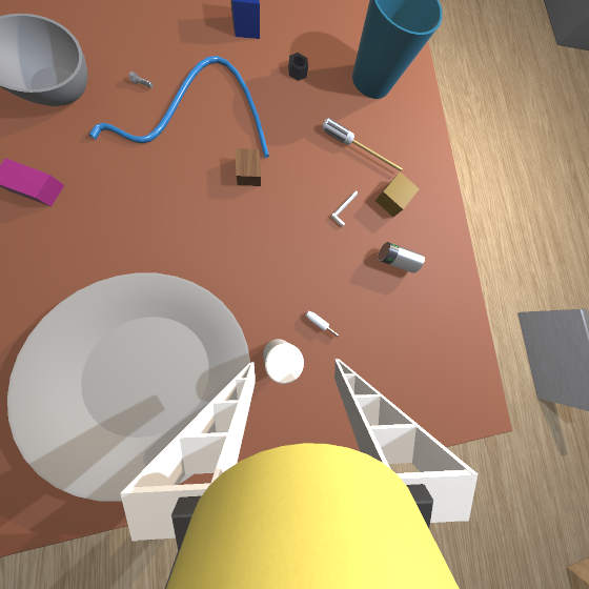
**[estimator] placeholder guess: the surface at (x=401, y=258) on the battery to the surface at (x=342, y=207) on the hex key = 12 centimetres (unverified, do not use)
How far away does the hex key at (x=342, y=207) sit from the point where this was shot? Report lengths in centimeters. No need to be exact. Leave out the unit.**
29

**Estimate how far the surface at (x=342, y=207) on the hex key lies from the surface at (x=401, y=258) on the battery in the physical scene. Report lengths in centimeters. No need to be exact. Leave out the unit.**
10

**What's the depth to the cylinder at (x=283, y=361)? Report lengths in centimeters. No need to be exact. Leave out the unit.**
19

